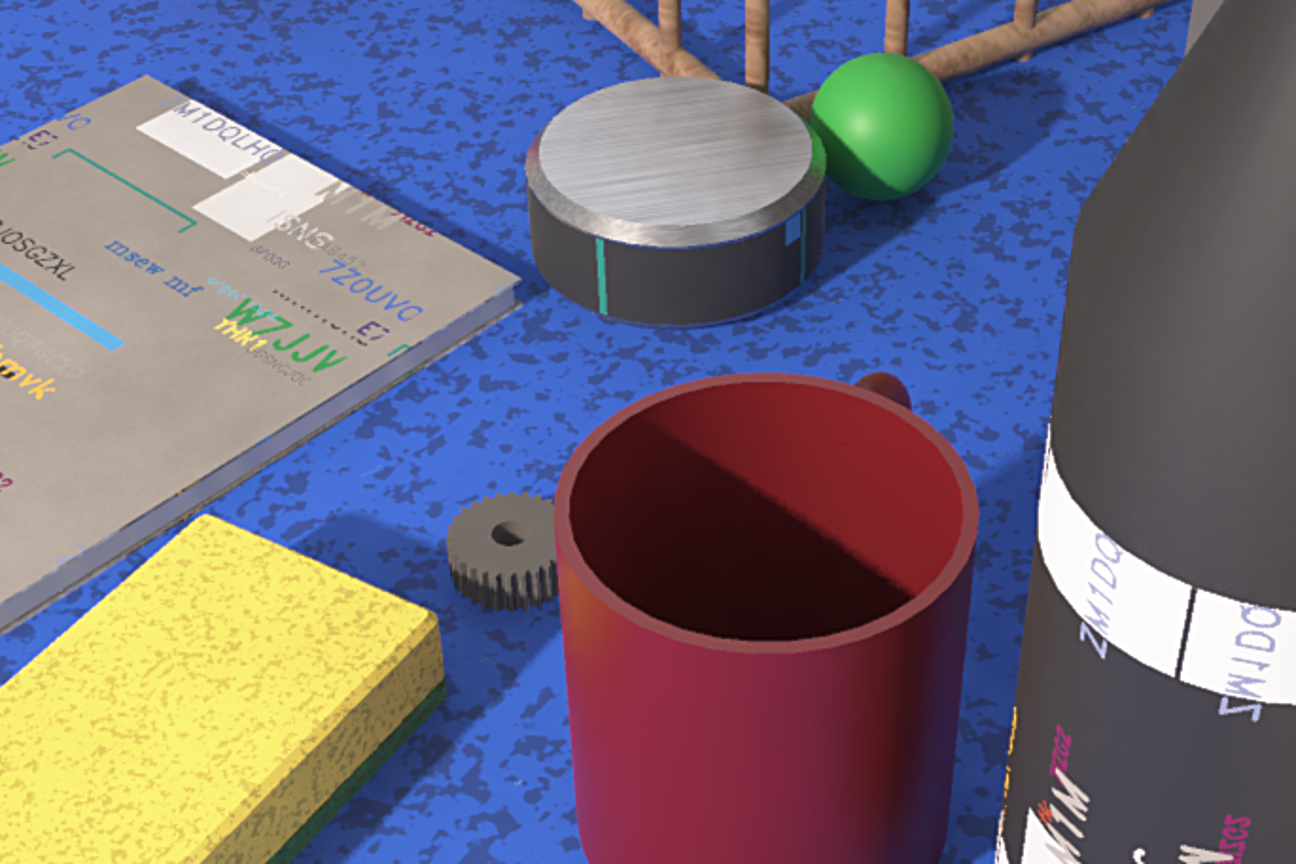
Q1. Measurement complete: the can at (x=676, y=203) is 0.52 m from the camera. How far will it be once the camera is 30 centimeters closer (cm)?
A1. 22 centimeters

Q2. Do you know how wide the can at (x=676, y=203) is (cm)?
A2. 7 centimeters

